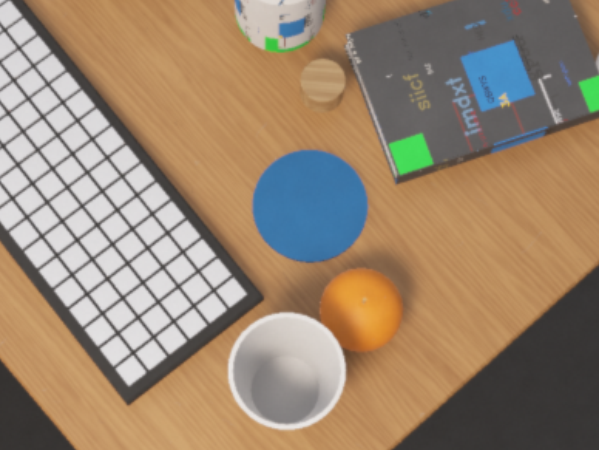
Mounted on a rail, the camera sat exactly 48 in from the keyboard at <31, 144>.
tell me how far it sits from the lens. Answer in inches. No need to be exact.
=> 48 in
